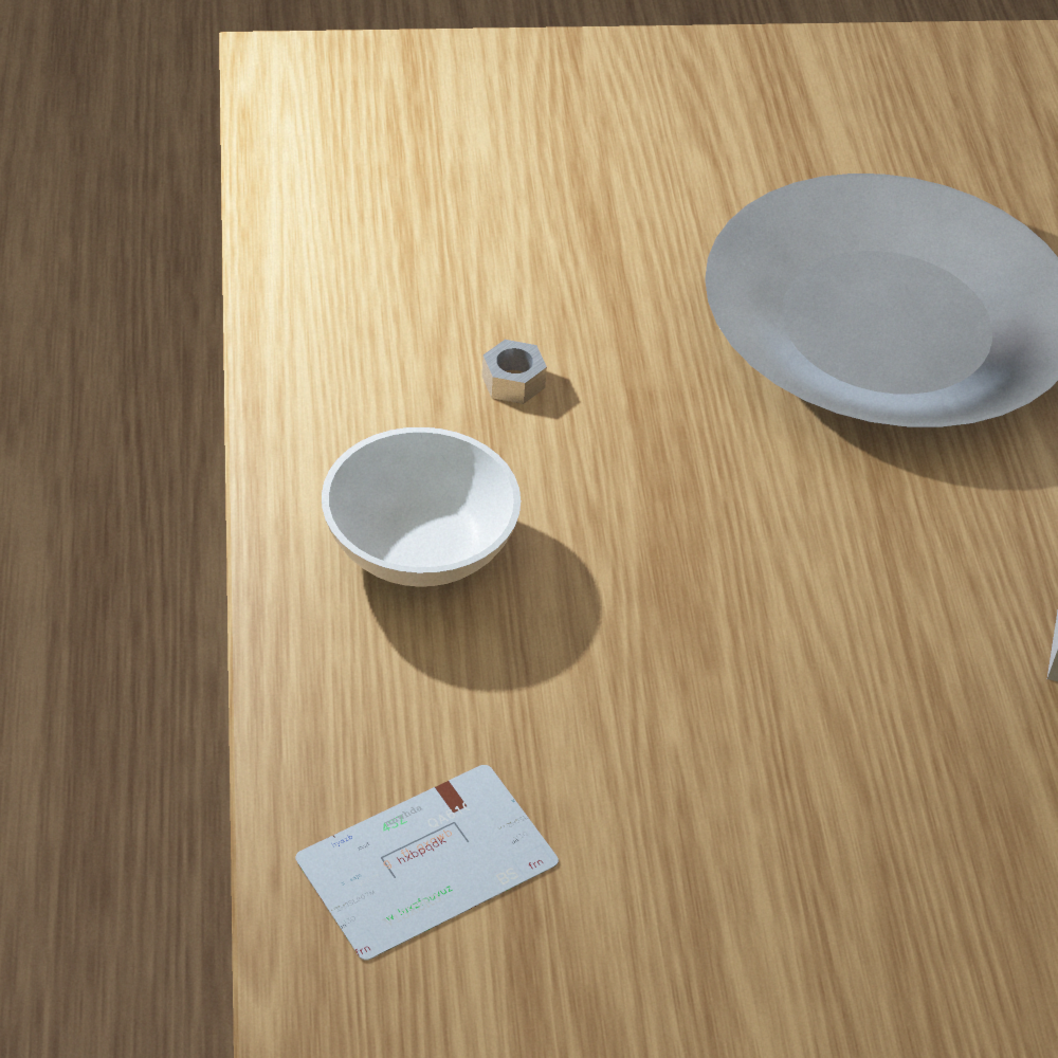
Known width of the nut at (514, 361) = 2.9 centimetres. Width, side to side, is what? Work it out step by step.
Physical span = 2.9 cm (given)
Answer: 2.9 cm
